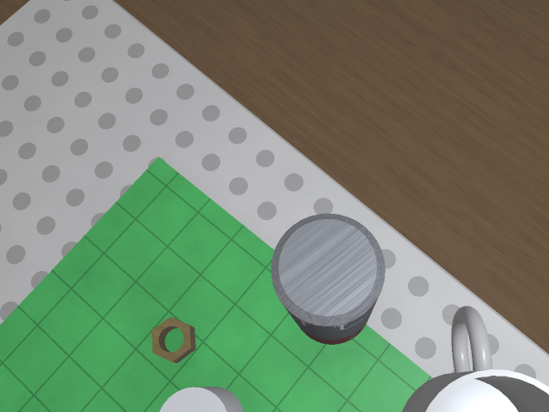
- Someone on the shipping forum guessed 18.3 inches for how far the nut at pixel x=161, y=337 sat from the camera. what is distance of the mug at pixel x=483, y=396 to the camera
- Looks like 13.6 inches.
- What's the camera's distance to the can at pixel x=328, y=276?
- Looks like 9.8 inches.
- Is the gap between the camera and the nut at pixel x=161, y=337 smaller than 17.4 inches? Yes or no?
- Yes.
